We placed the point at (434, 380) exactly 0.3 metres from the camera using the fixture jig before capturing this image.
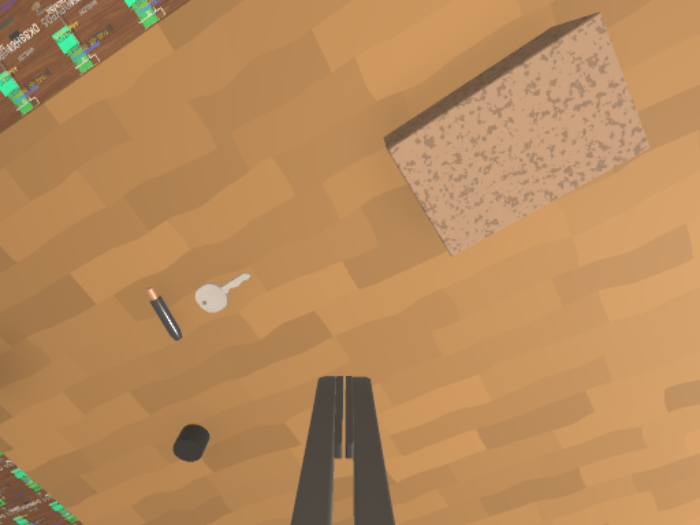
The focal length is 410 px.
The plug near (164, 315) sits 0.28 metres from the camera.
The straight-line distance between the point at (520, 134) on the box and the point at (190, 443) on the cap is 0.31 metres.
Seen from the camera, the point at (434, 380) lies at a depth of 0.3 metres.
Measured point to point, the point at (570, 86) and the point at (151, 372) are 0.32 metres apart.
